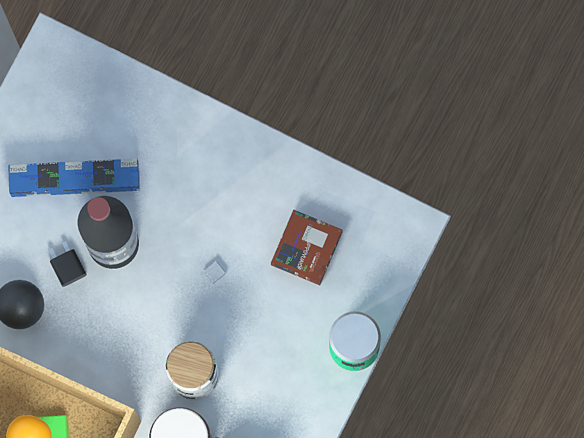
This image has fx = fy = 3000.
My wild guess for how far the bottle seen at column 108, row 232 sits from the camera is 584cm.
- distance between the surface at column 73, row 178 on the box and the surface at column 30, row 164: 7cm
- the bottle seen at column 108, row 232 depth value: 421cm
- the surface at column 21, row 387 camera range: 440cm
